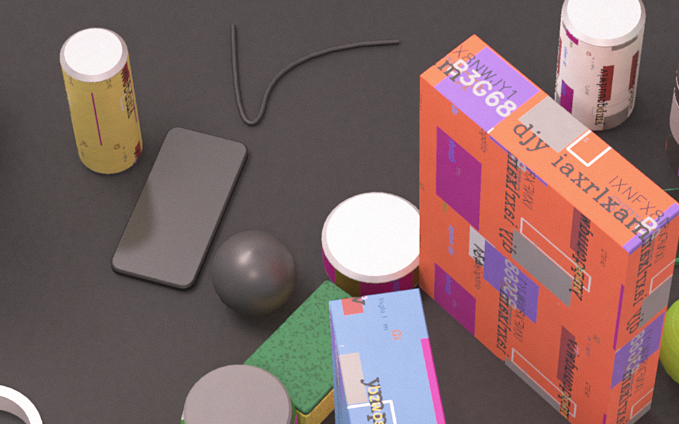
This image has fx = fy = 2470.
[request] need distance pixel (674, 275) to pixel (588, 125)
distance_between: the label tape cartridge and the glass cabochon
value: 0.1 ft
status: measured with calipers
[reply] Approx. 0.5 ft.
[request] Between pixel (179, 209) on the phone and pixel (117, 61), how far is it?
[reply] Approx. 0.5 ft.
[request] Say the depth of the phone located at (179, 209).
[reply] Approx. 6.5 ft.
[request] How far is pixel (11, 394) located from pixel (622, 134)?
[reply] Approx. 1.8 ft.
